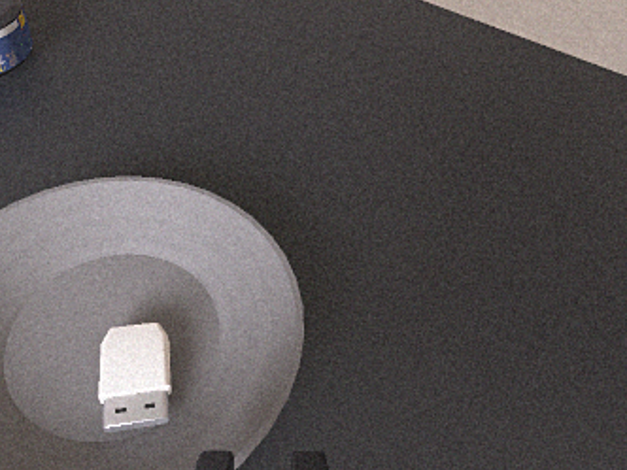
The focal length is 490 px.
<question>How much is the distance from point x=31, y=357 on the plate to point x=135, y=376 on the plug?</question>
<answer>Approximately 4.6 centimeters.</answer>
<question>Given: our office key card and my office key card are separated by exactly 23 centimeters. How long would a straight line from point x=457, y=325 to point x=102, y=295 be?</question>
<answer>Approximately 16 centimeters.</answer>
